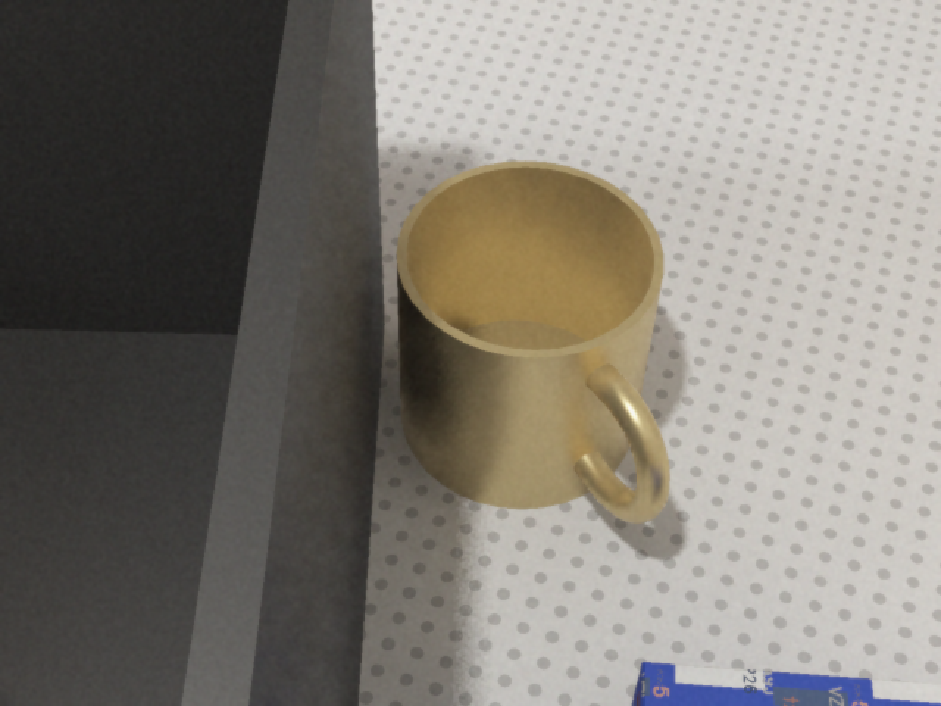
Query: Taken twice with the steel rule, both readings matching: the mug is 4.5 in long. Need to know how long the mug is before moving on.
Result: 4.5 in end to end.
